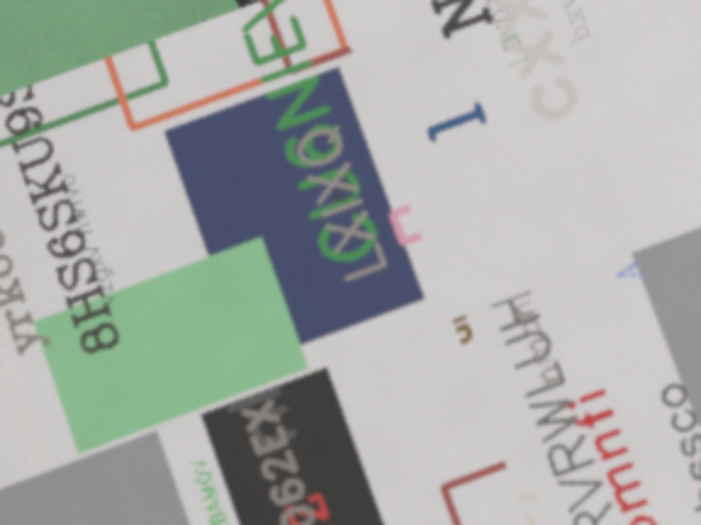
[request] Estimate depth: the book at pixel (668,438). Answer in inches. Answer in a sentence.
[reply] The z-distance from the camera to the book at pixel (668,438) is 6.1 inches.
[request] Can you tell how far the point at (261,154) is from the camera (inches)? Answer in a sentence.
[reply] The range from the camera to the point at (261,154) is 6.5 inches.
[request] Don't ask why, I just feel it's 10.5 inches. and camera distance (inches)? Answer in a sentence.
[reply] The point at (261,154) sits 6.5 inches from the camera.
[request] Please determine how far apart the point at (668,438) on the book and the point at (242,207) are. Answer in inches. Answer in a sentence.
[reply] A string stretched from the point at (668,438) on the book to the point at (242,207) would measure 1.7 inches.
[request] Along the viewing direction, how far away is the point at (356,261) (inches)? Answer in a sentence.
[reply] The point at (356,261) is at a depth of 6.4 inches.
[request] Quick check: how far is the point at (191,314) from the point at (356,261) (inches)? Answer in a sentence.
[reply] Between the point at (191,314) and the point at (356,261), the distance is 0.6 inches.
